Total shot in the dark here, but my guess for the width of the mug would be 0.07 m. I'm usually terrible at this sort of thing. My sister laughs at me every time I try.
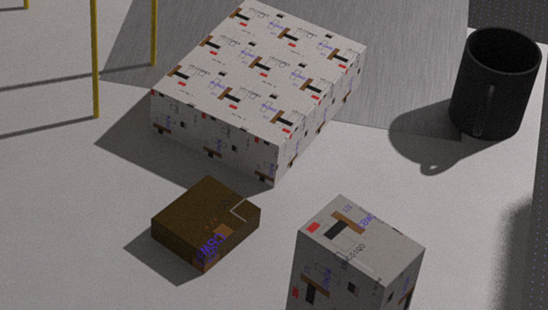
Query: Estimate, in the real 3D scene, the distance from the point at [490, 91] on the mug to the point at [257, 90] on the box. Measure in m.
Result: Approx. 0.26 m
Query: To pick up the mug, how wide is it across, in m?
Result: Approx. 0.09 m
